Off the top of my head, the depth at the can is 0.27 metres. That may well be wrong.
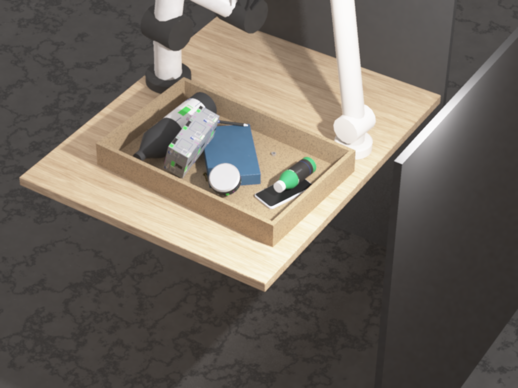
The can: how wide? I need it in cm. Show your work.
Distance from the camera ≈ 403.0 cm
Edge pixels: (211, 186), (239, 172)
Apparent size = √((239 − 211)² + (186 − 172)²) = 31 px
Focal length ≈ 1490 px
True size = distance from the camera × apparent size / focal length = 403.0 × 31 / 1490 = 8.4 cm
